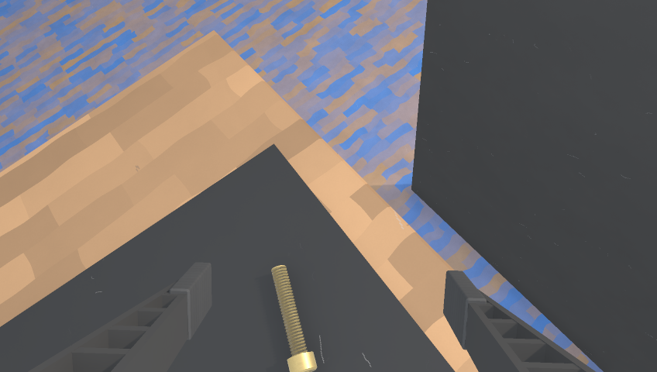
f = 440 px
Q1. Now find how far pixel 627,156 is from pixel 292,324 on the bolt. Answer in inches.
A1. That's roughly 13.8 inches.

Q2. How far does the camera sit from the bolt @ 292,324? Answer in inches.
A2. Roughly 8.1 inches.

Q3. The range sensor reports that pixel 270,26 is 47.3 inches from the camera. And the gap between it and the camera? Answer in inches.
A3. You said it's 47.3 inches.

